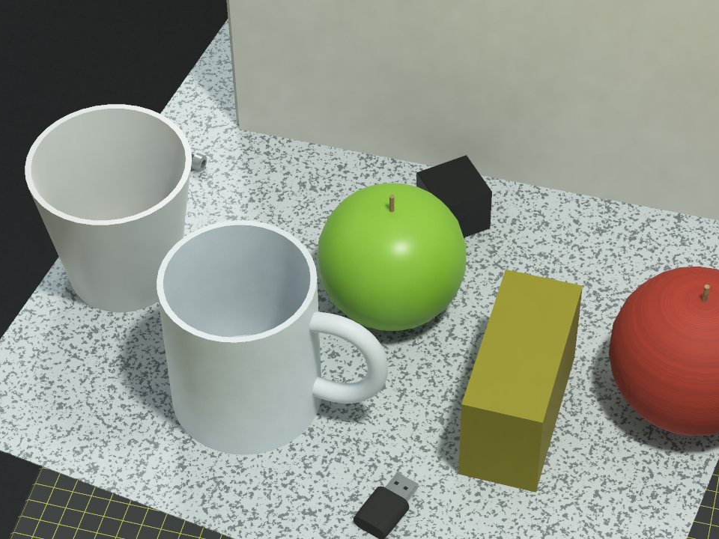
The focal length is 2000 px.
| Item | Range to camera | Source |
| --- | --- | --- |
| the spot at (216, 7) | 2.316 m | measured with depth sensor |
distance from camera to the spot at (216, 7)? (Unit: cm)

231.6 cm

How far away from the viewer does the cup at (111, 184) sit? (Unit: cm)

approximately 105.3 cm

